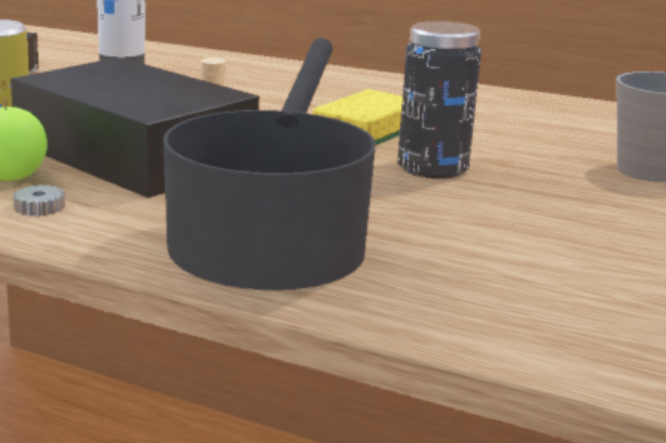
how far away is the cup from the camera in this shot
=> That's 1.02 metres.
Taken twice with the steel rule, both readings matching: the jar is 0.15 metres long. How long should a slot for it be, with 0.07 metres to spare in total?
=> Going by the figure you gave, it's 0.22 metres.
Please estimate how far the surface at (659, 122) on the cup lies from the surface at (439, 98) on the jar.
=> It comes to 0.21 metres.
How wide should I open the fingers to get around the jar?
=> 0.07 metres
